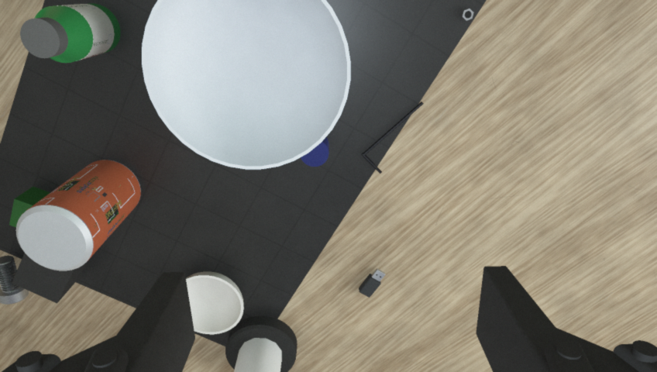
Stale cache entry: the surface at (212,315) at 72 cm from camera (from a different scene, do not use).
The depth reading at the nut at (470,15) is 44.5 cm.
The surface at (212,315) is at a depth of 57.5 cm.
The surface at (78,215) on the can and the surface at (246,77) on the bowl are 20.1 cm apart.
